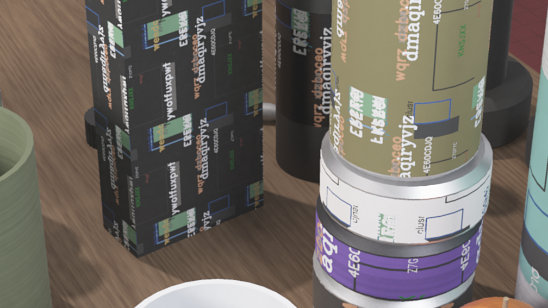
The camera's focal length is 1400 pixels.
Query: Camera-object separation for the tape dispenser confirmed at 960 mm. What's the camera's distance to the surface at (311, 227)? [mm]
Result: The camera is 814 mm from the surface at (311, 227).
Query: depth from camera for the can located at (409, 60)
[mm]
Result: Approximately 626 mm.
